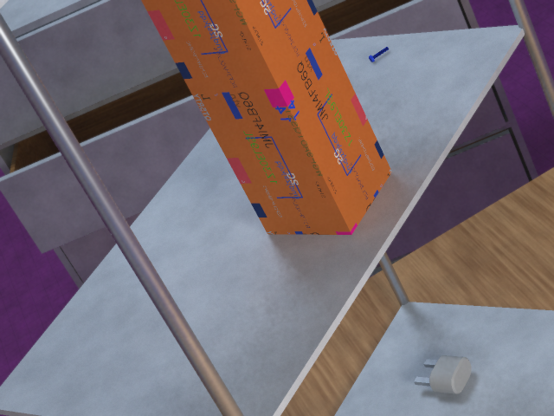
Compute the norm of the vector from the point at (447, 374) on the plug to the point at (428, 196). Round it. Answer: 1.2 m
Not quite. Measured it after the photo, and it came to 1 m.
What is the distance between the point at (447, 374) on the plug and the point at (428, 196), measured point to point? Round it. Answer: 1 m
